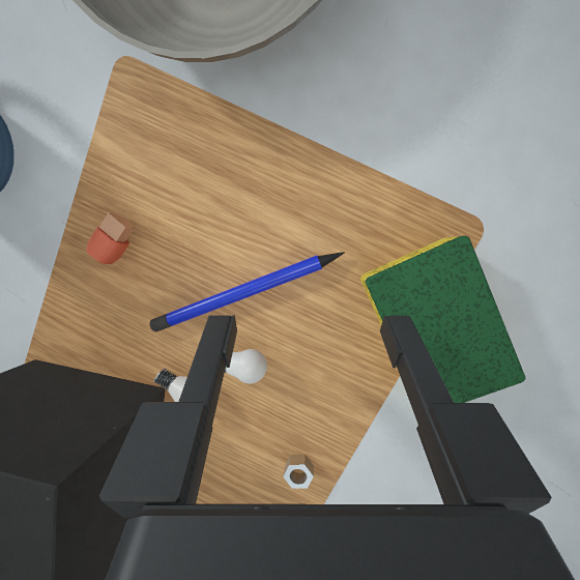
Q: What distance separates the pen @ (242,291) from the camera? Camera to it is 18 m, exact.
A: About 18 centimeters, going by the photo. Is 18 m a typo?
